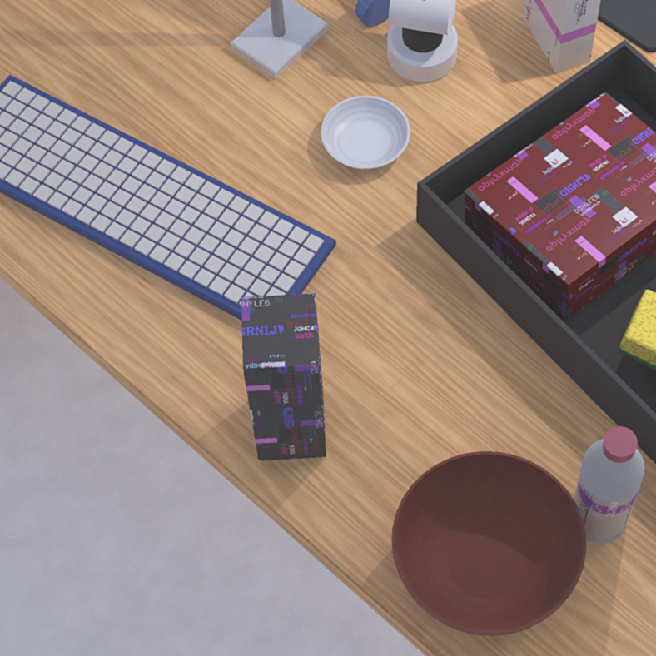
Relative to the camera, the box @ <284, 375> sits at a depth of 1.5 meters.
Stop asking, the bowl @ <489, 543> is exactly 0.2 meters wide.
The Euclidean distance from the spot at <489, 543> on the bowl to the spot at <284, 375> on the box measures 0.3 meters.
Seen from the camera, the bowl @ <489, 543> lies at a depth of 1.7 meters.
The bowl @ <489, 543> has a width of 0.2 meters.
